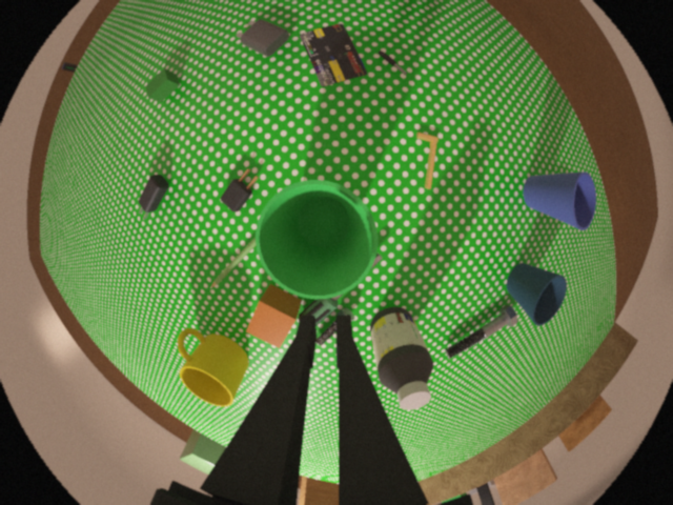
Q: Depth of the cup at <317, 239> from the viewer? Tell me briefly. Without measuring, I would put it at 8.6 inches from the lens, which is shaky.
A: 9.6 inches or so.
